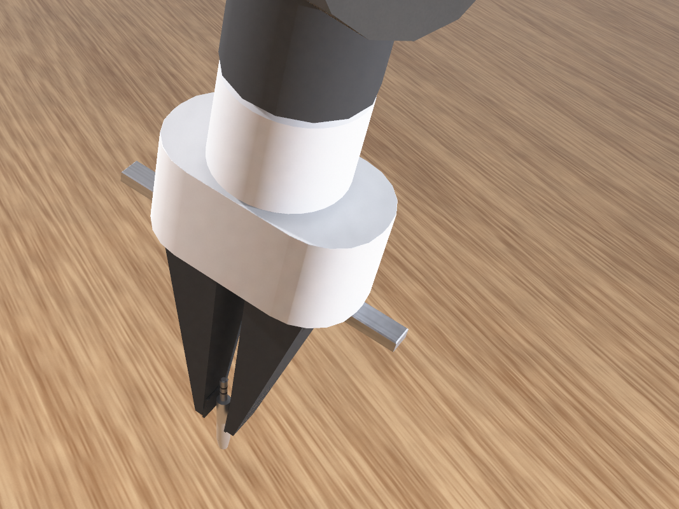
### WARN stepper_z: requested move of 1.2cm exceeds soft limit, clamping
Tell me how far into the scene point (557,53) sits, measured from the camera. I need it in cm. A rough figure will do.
213cm.

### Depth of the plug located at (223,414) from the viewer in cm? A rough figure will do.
52cm.

